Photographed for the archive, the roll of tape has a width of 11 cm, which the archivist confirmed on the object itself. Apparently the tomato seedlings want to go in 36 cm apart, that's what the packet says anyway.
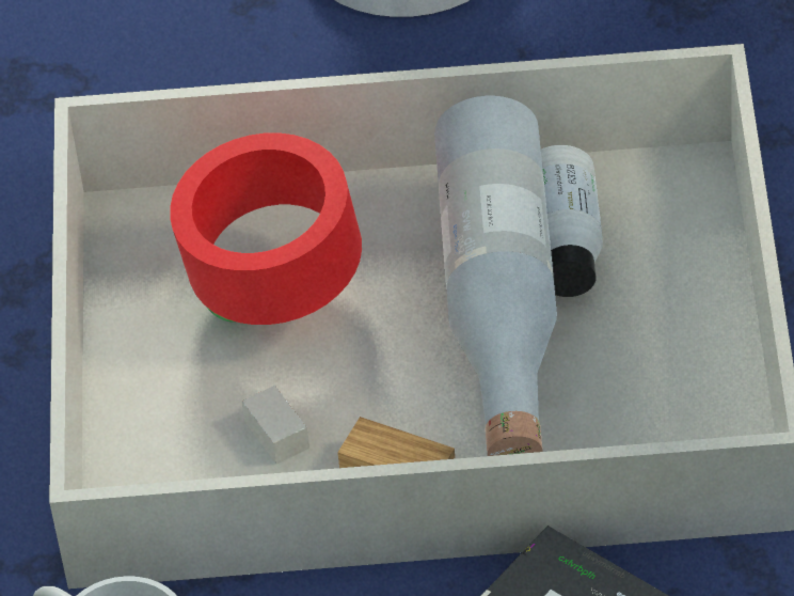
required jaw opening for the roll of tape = 11 cm
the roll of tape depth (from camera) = 239 cm
